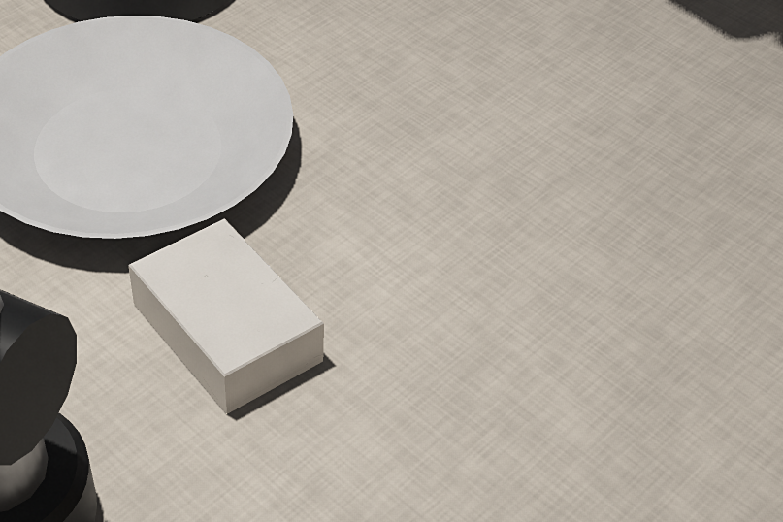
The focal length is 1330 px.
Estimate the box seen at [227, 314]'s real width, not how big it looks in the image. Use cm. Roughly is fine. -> 6 cm
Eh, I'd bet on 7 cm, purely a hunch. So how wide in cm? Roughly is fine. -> 6 cm
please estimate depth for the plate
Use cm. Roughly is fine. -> 68 cm
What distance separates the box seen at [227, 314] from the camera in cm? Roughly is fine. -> 57 cm
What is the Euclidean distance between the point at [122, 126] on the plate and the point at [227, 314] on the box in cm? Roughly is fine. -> 16 cm
